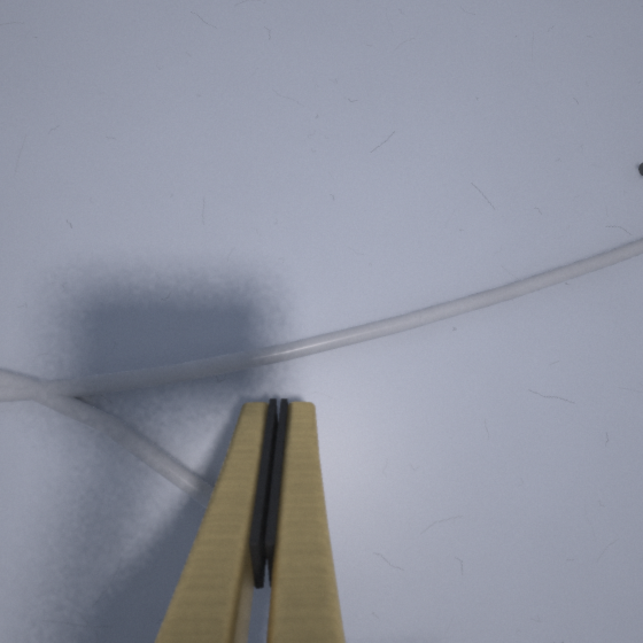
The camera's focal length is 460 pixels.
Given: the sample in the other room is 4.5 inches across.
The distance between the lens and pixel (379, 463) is 4.6 inches.
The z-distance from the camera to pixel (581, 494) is 4.9 inches.
